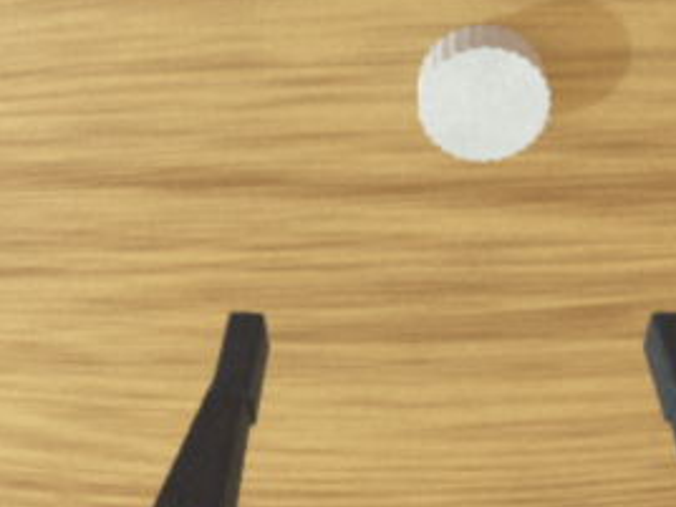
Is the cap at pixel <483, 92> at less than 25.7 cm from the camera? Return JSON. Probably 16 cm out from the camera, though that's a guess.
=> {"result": true}
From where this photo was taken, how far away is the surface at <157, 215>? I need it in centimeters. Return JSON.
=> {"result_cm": 27.4}
